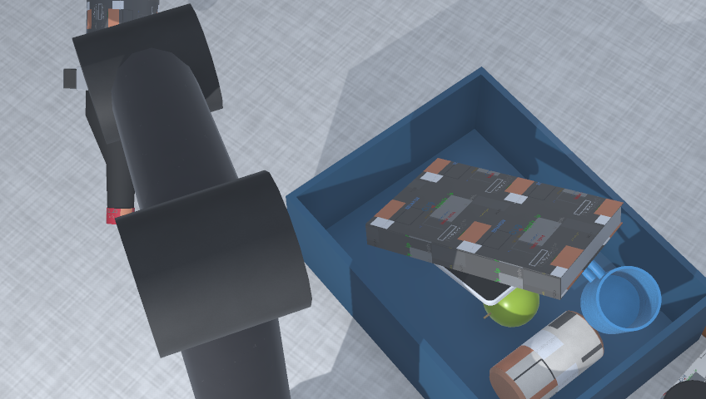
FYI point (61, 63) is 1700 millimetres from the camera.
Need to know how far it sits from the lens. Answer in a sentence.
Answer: The distance from the camera to point (61, 63) is 1700 millimetres.
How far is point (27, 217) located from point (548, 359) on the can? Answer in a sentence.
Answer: The direct distance between point (548, 359) on the can and point (27, 217) works out to 655 millimetres.
